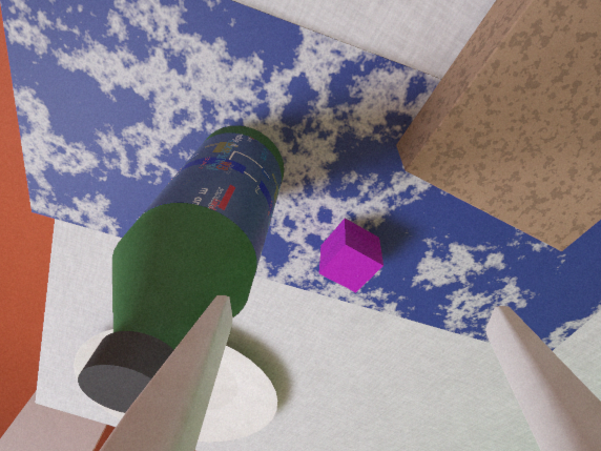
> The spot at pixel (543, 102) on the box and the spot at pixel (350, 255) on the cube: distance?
Around 149 mm.
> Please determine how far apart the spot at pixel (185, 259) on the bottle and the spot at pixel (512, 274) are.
approx 279 mm
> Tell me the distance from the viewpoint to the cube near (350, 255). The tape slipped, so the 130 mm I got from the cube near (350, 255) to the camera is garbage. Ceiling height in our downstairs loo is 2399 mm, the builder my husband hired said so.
Depth: 260 mm.
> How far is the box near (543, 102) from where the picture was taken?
About 179 mm.
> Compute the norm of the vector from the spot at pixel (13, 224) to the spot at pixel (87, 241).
The distance is about 1584 mm.
